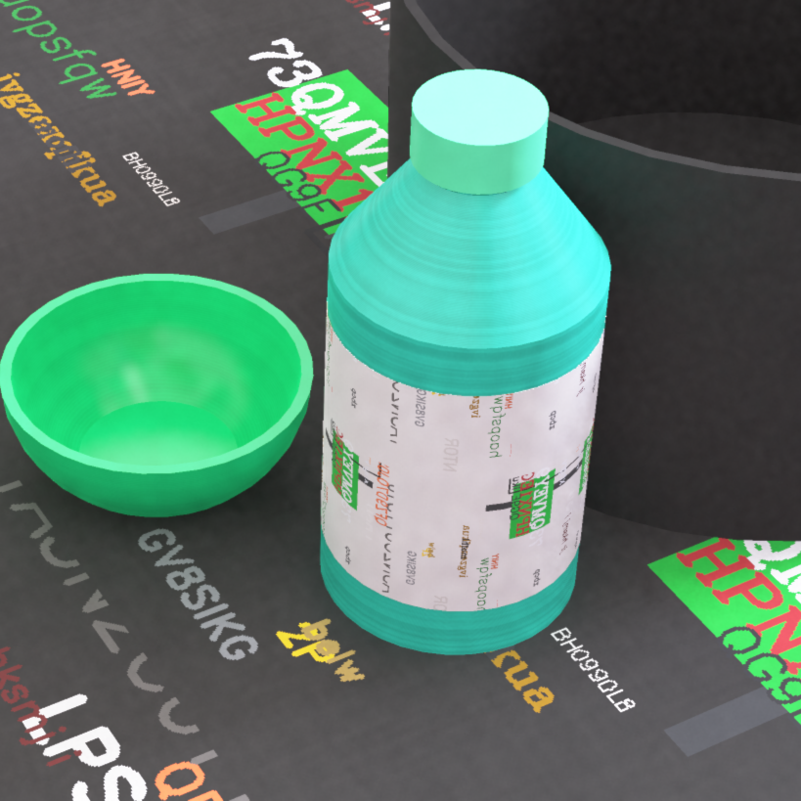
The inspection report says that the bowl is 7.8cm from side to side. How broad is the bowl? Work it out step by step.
Physical size ~ 7.8 cm (from the question)
Answer: 7.8 cm
